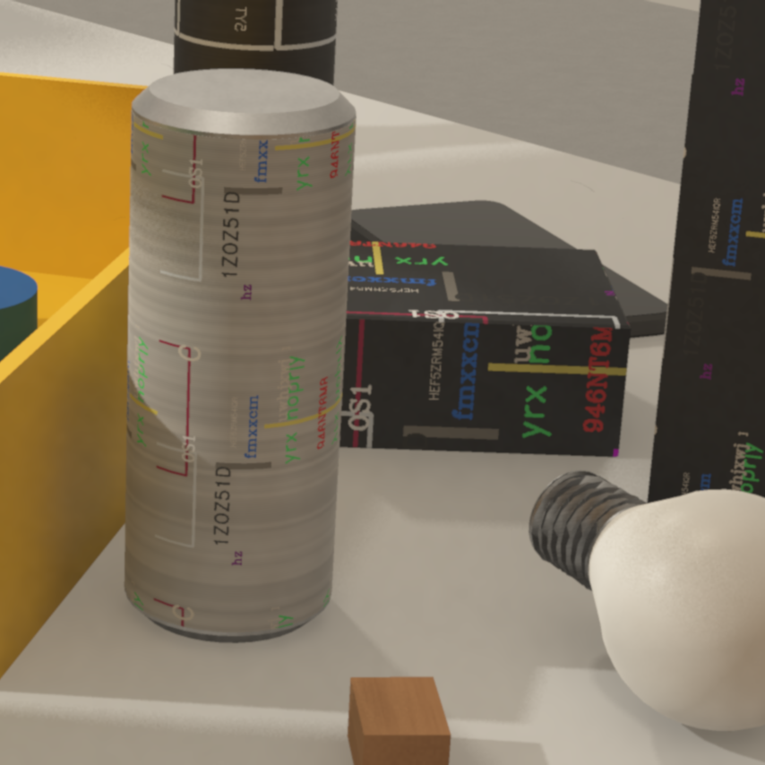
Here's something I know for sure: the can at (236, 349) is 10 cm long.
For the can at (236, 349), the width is 4 cm.
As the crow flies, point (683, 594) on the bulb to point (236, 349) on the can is 8 cm.
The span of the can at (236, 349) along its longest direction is 10 cm.
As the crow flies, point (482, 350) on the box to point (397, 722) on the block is 14 cm.
